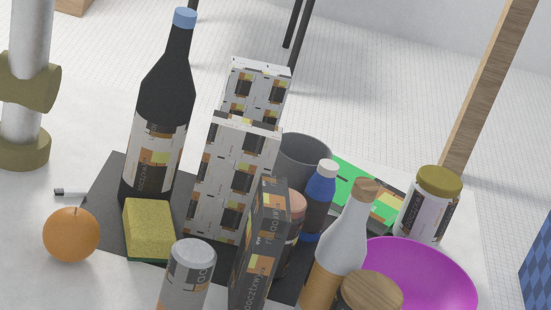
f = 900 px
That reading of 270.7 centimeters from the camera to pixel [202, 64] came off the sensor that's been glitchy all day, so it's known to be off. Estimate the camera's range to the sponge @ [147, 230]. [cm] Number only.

118

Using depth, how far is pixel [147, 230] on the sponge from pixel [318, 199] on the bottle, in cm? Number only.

25.3

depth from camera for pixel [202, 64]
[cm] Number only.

317

